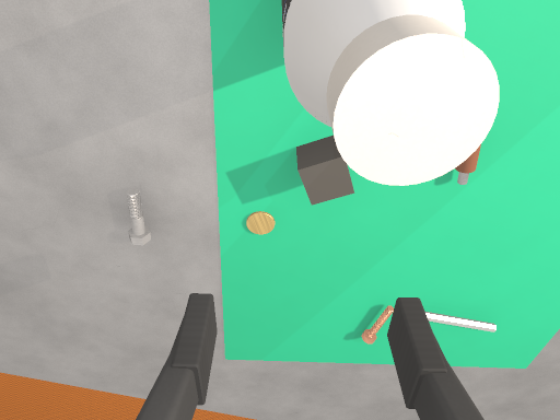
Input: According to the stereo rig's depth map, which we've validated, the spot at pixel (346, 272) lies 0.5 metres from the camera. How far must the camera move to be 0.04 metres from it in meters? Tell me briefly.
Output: That comes to 0.46 metres.
